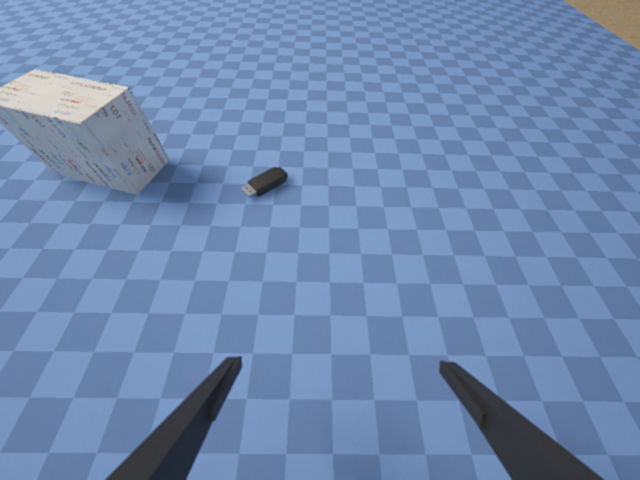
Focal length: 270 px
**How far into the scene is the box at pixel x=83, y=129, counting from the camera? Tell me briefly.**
Roughly 204 millimetres.

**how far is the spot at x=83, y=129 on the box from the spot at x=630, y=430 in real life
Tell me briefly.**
Roughly 428 millimetres.

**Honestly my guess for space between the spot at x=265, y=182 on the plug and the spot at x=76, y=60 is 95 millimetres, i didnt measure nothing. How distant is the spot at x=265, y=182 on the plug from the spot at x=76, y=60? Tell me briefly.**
roughly 426 millimetres

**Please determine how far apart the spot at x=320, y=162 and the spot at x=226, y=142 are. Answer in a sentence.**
My estimate is 115 millimetres.

